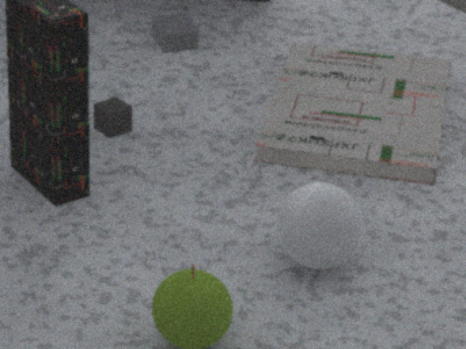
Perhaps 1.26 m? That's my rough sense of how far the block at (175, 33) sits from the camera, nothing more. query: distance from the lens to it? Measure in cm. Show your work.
Physical span ≈ 5.2 cm
Edges: (152, 35), (198, 30)
Span in pixels = √((198 - 152)² + (35 - 30)²) = 46 px
Focal length ≈ 1420 px
Depth = focal length × physical span / span in pixels = 1420 × 5.2 / 46 = 160.5 cm
